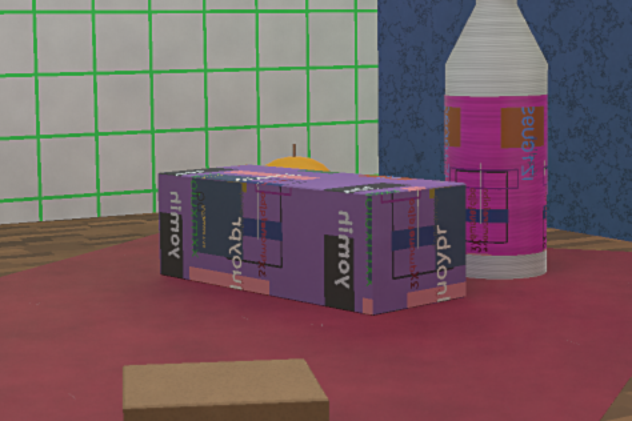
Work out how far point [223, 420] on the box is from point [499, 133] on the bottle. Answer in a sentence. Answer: That's roughly 437 mm.
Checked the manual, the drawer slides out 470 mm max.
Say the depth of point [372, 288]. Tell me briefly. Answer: About 764 mm from the camera.
